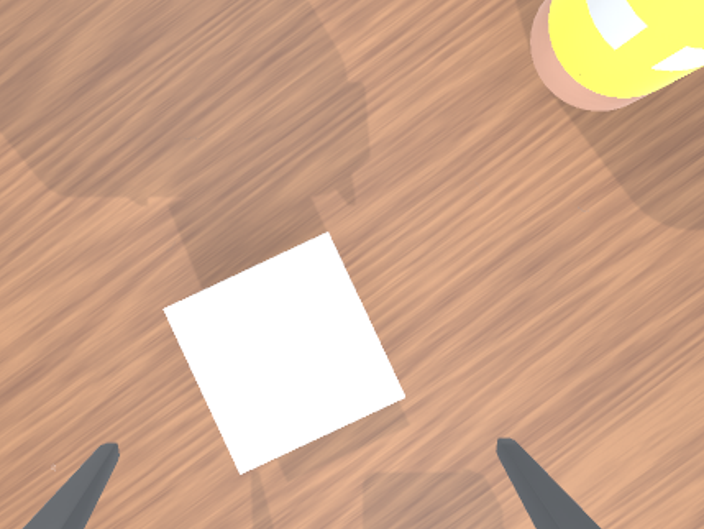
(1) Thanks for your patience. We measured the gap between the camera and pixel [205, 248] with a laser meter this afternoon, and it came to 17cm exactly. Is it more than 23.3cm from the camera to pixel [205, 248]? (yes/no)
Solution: no
